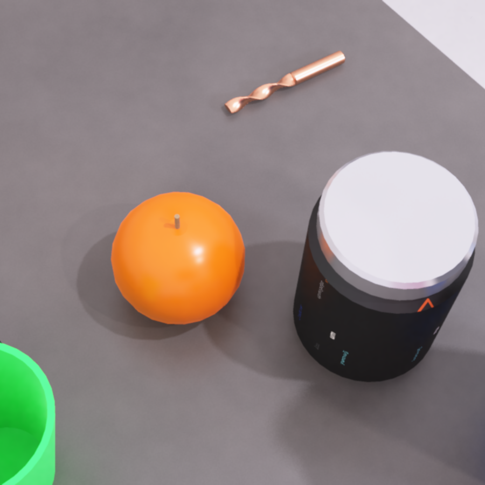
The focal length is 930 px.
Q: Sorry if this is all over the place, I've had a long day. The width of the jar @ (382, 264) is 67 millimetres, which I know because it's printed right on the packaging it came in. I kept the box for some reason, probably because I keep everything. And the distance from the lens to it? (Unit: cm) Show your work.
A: Real size = 6.7 cm (given)
Edge pixels: (308, 229), (454, 302)
Size in pixels = sqrt((454 - 308)**2 + (302 - 229)**2) = 163 px
Distance from the camera = focal length * real size / size in pixels = 930 * 6.7 / 163 = 38.2 cm
